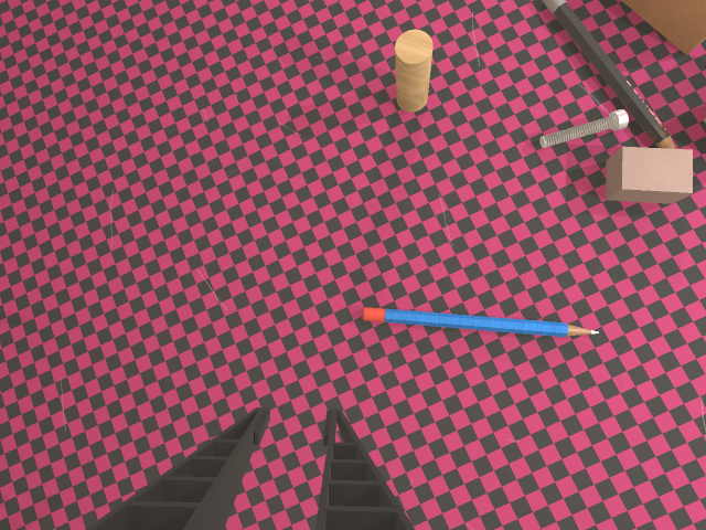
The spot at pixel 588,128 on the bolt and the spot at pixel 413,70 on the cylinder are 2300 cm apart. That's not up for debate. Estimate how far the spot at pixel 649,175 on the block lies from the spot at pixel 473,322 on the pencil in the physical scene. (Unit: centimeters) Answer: 13.7 cm
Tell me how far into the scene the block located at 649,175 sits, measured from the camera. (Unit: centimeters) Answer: 26.9 cm
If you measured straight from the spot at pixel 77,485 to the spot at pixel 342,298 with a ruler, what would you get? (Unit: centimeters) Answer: 21.8 cm
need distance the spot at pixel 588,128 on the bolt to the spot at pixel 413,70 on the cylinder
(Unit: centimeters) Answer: It looks closer to 12.3 cm, so I'd double-check that 2300 cm.
